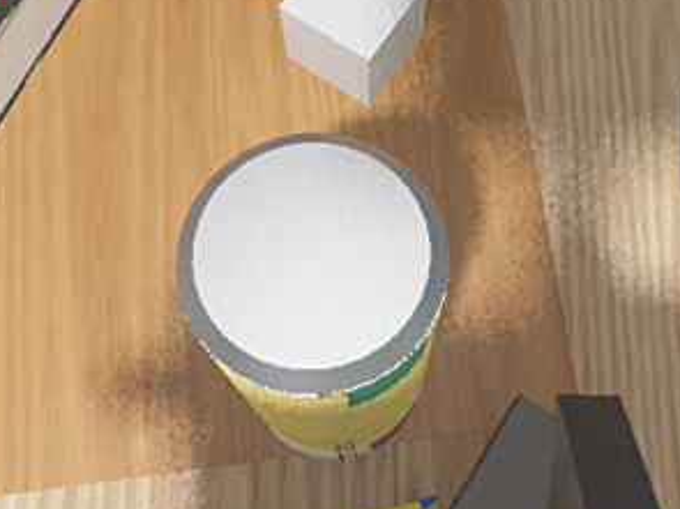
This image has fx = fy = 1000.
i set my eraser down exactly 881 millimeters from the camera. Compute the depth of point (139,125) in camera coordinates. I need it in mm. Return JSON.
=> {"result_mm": 347}
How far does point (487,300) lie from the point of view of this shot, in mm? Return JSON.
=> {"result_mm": 325}
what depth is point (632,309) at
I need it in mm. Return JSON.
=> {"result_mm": 323}
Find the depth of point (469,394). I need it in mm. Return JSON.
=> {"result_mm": 316}
